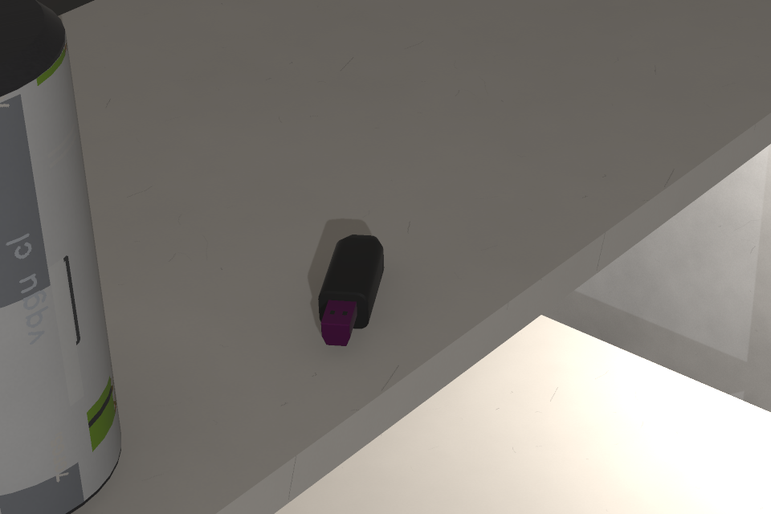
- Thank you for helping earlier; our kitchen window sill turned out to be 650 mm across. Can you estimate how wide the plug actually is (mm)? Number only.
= 15
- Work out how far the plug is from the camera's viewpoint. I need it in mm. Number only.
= 486
